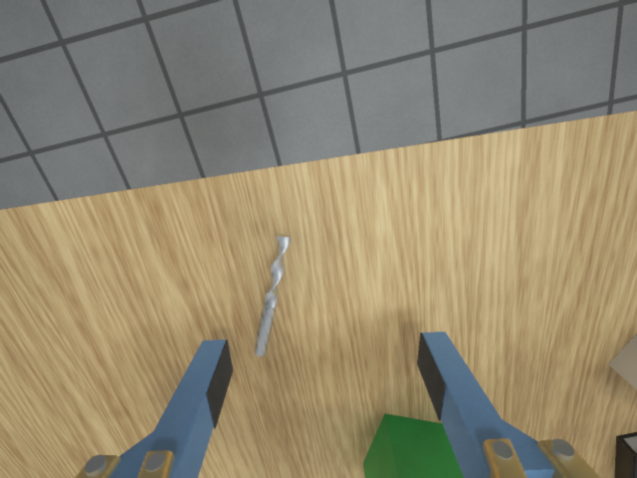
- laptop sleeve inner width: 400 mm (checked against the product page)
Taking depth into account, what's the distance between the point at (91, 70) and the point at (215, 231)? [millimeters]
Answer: 69
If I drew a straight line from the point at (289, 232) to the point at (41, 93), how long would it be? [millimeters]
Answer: 99
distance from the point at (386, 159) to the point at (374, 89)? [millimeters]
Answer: 25
